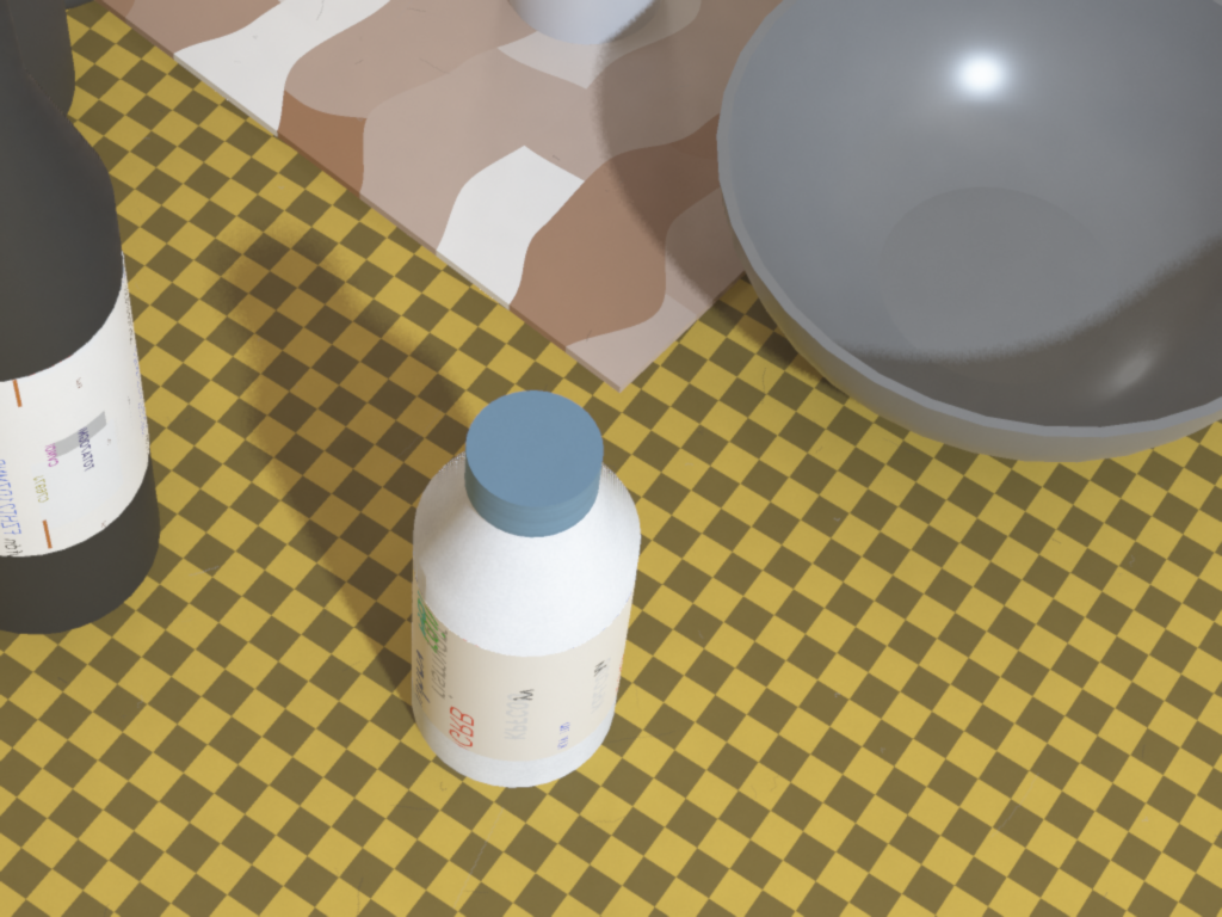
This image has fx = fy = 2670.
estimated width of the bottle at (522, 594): 0.05 meters
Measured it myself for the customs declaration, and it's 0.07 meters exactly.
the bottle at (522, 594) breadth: 0.07 meters
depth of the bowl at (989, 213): 1.07 meters
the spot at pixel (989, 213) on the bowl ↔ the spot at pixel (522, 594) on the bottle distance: 0.33 meters
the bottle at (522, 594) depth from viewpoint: 0.83 meters
